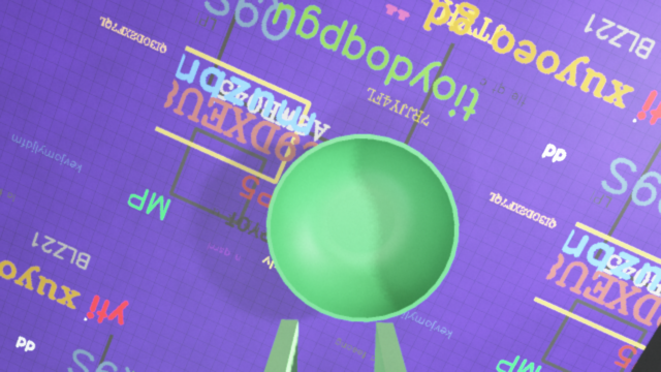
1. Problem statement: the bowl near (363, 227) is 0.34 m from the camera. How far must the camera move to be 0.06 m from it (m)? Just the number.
0.28
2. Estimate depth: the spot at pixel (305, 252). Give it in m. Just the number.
0.33
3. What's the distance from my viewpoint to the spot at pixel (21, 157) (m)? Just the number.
0.35
